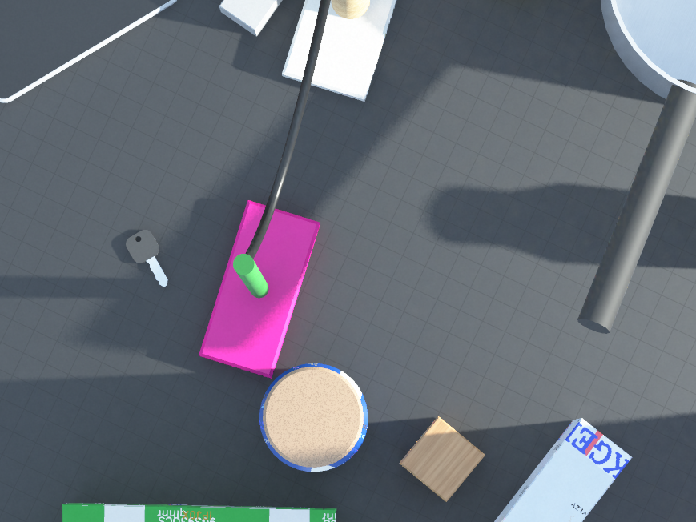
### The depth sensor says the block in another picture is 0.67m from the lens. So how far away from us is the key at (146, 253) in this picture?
Approx. 2.11m

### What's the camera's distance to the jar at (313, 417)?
Approx. 2m

